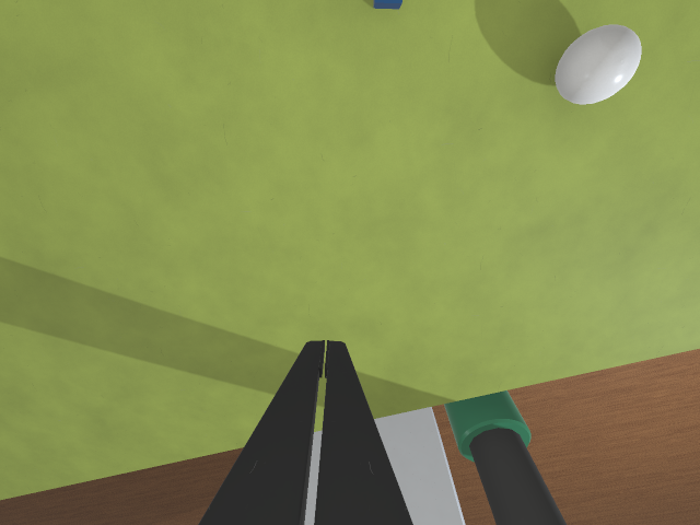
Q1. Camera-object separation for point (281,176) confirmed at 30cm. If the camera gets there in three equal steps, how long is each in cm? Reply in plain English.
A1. Going by the figure you gave, it's 10cm.

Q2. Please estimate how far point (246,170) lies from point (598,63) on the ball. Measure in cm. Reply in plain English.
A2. It comes to 29.8cm.

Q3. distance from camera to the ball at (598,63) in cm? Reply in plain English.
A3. The camera is 21.7cm from the ball at (598,63).

